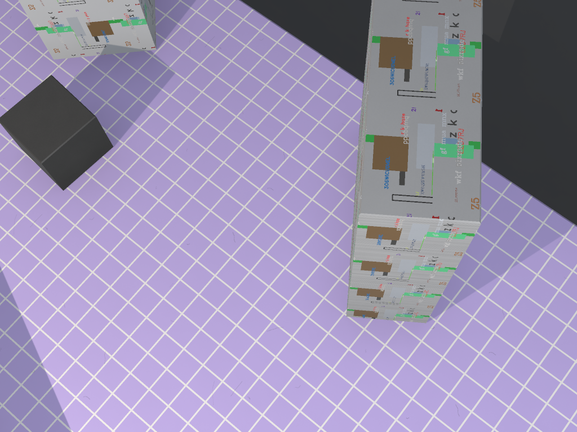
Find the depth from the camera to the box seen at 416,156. ~15in
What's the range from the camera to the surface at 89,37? ~24.9in
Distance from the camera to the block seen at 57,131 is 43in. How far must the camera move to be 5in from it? 38in
